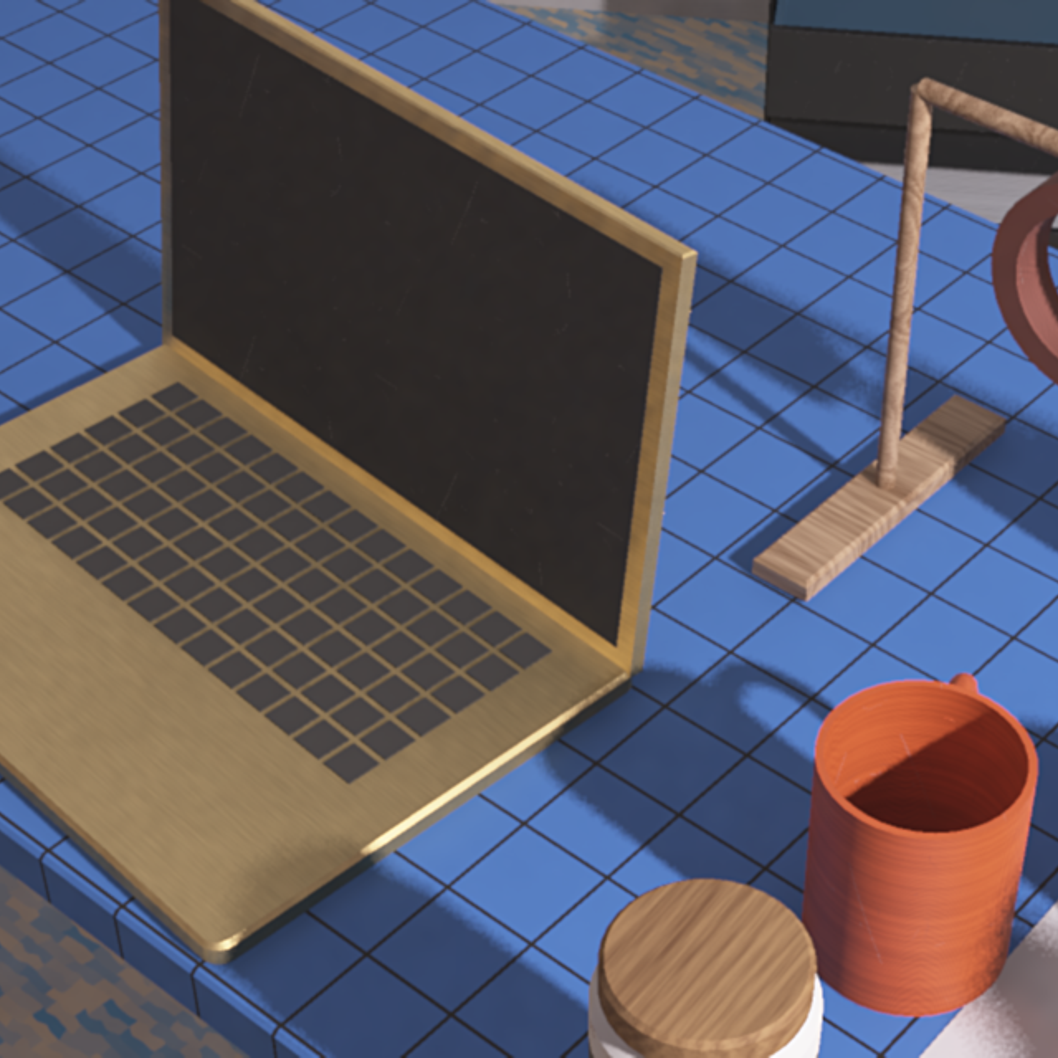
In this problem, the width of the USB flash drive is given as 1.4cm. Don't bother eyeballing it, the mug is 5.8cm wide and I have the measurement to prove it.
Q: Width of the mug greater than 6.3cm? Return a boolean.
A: False
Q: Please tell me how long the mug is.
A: 9.4cm.
